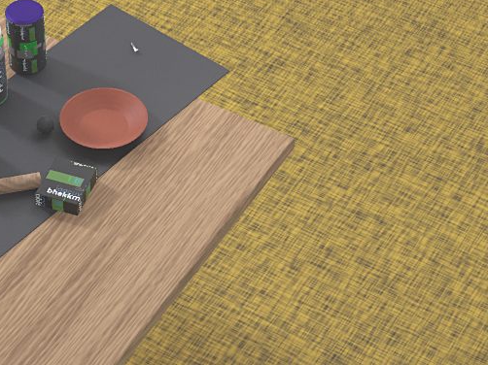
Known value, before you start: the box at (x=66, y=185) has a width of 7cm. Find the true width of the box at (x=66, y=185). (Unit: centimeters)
7cm
